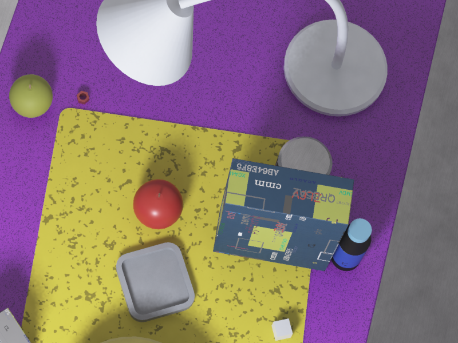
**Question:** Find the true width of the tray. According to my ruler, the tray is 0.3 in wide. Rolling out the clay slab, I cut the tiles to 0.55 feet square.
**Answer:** That 0.3 in doesn't fit this picture. I'd estimate 0.3 feet.

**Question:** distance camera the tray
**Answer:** 6.8 feet

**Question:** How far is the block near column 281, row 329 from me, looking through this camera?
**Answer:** 6.7 feet

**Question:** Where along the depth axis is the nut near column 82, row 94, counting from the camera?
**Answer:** 7.1 feet

